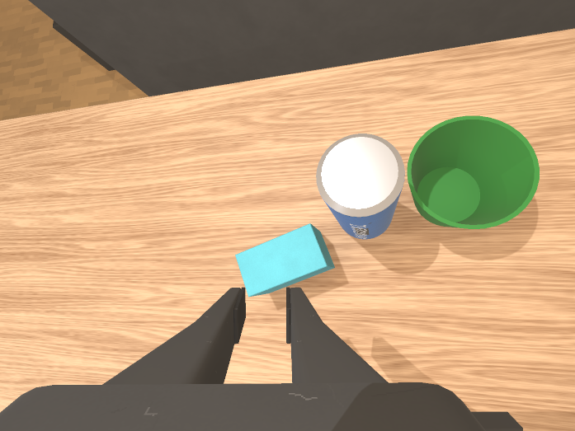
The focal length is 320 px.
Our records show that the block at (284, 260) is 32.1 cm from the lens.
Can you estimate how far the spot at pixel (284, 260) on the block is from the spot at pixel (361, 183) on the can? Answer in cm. 13.1
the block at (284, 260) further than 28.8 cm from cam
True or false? True.
